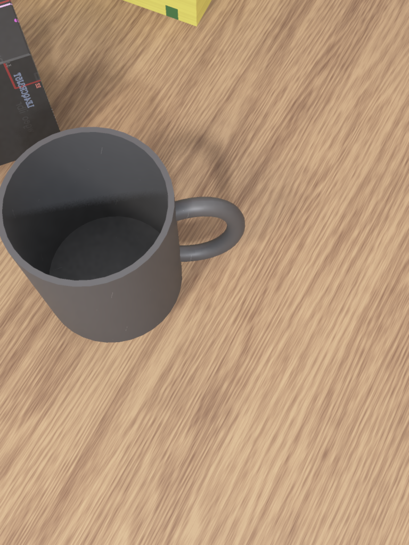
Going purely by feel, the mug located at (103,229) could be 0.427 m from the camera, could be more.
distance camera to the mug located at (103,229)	0.403 m.
